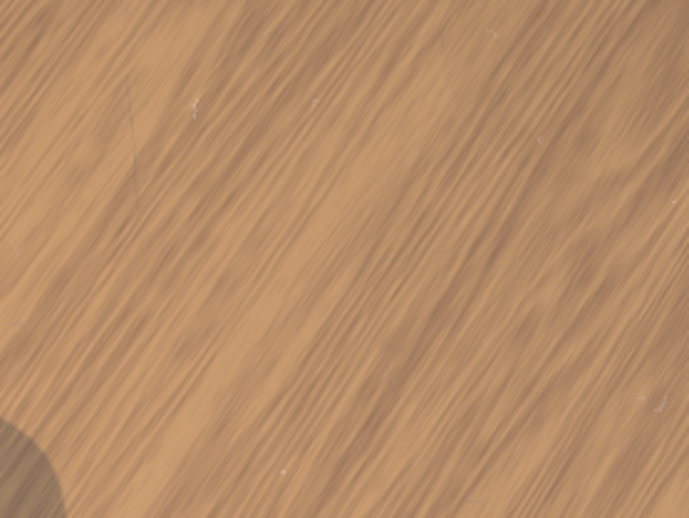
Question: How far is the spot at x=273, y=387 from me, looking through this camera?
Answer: approx. 43.3 in

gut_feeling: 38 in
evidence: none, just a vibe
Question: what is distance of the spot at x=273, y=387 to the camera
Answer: approx. 43.3 in

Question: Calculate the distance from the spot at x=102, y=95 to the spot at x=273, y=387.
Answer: approx. 4.7 in

